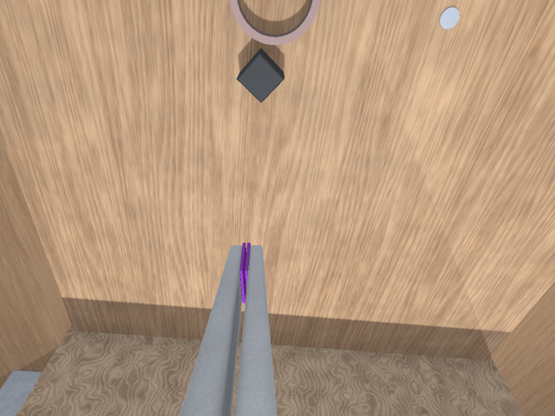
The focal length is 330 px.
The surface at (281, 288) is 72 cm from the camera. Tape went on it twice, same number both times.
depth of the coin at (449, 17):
43 cm.
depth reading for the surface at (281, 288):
72 cm.
